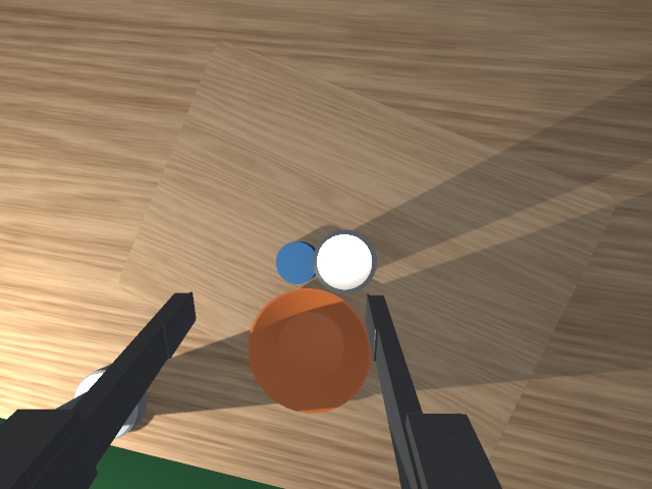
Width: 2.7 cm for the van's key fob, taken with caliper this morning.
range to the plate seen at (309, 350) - 41 cm
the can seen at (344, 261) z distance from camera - 27.3 cm
